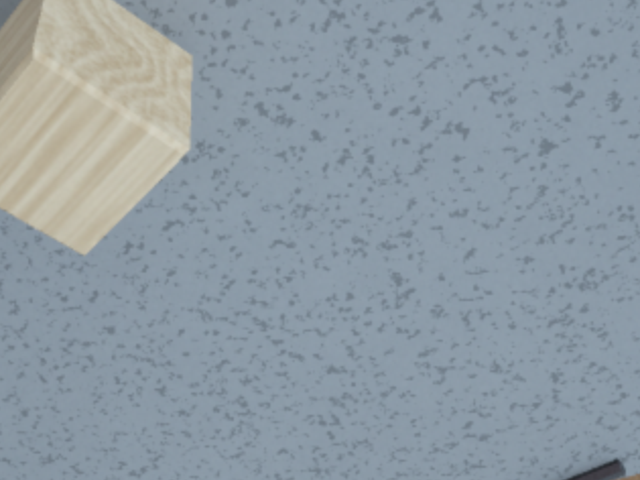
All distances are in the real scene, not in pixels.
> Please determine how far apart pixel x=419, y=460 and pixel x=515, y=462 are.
3.2 centimetres
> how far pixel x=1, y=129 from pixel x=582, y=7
13.5 centimetres
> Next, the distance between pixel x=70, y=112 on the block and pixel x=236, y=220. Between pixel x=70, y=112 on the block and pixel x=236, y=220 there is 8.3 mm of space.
I think there's been a mix-up: it looks like 8.3 centimetres, not 8.3 mm.
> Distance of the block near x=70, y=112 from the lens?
21 centimetres
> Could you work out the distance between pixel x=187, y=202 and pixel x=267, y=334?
5.7 centimetres
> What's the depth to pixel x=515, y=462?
36.8 centimetres
